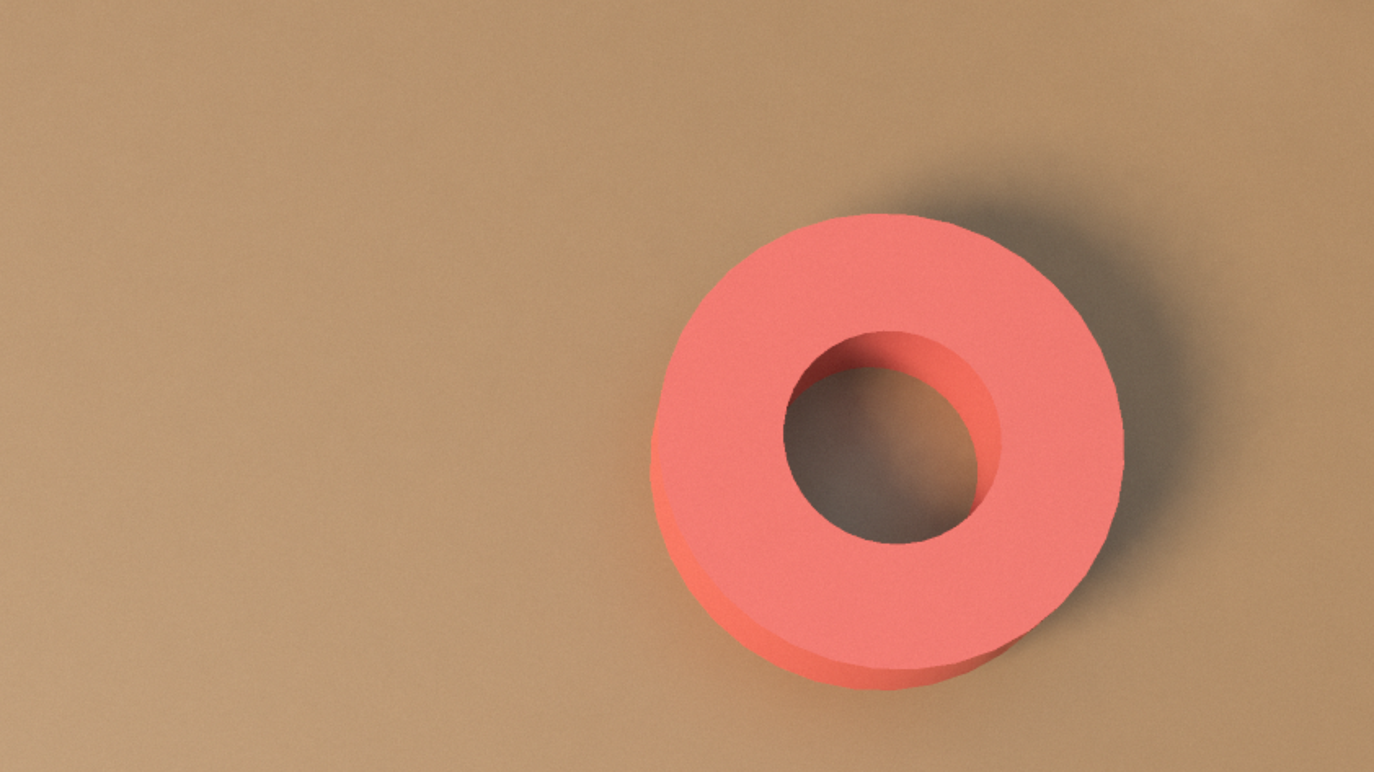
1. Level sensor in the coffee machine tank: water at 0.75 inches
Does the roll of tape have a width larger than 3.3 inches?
nope
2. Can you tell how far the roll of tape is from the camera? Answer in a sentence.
I'd say 14.5 inches.
